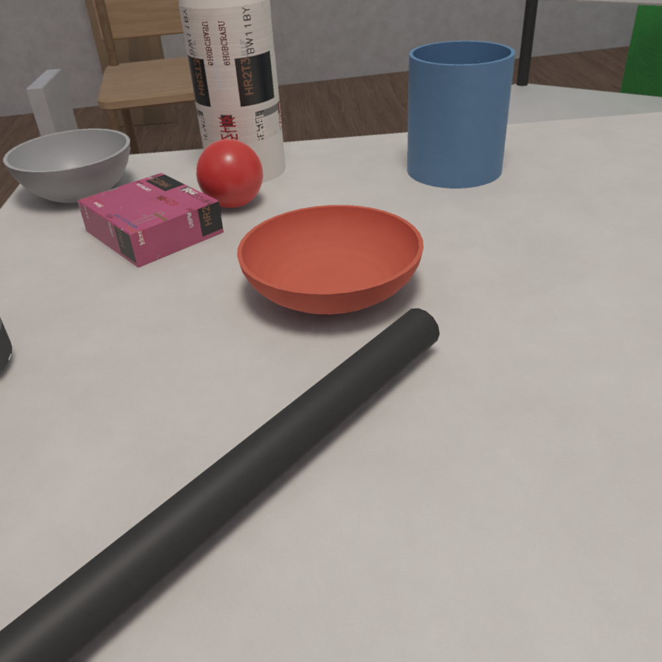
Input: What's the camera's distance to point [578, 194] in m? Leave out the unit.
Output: 0.547
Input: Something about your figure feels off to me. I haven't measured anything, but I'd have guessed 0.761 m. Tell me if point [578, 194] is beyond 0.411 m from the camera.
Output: yes
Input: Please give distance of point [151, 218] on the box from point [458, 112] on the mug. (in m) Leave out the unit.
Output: 0.263
